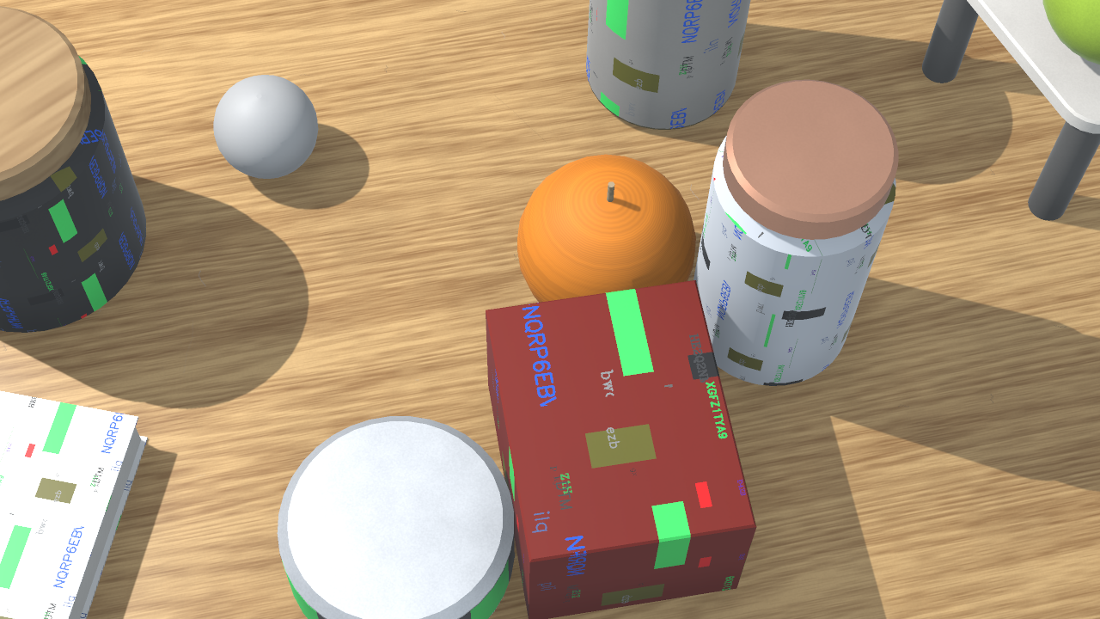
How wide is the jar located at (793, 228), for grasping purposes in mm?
About 62 mm.
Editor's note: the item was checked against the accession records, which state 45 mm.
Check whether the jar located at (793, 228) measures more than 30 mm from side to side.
Yes
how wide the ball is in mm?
30 mm
